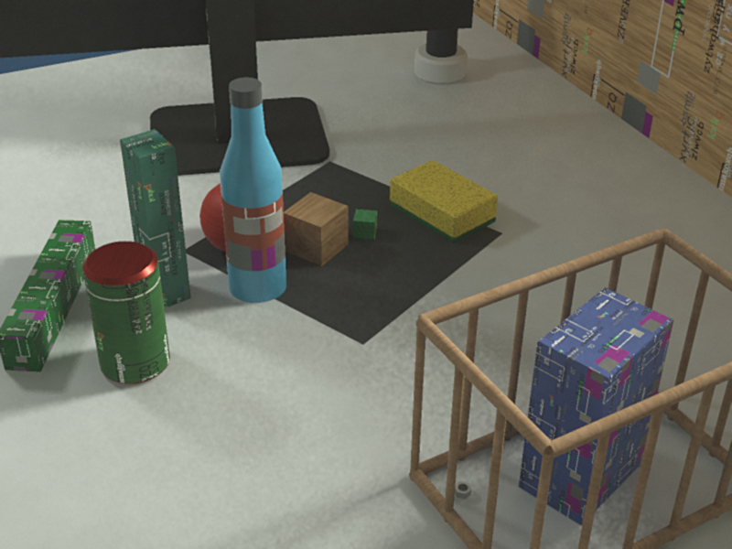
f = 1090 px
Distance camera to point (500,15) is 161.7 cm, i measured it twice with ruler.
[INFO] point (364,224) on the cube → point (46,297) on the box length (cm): 34
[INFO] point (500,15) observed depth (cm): 161.7
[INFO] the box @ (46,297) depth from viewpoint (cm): 102.3
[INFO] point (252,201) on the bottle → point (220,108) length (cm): 31.8
